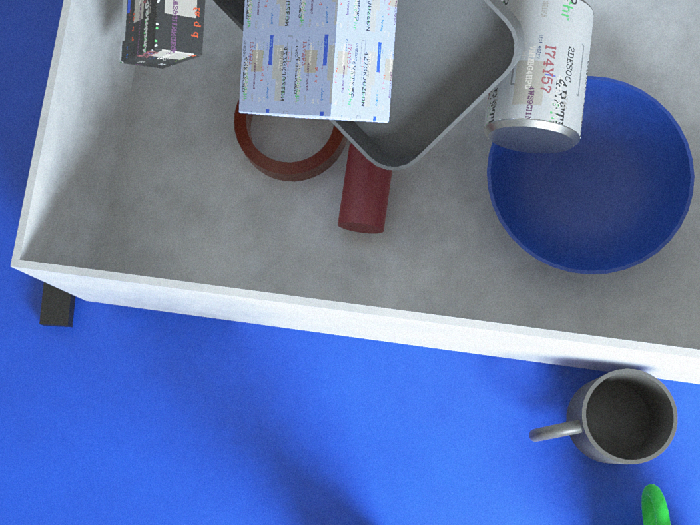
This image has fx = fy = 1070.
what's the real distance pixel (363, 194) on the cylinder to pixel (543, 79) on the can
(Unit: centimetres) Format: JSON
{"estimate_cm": 17.8}
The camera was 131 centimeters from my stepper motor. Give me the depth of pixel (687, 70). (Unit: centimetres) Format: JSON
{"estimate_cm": 92}
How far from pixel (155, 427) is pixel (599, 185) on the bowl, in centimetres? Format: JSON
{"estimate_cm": 42.7}
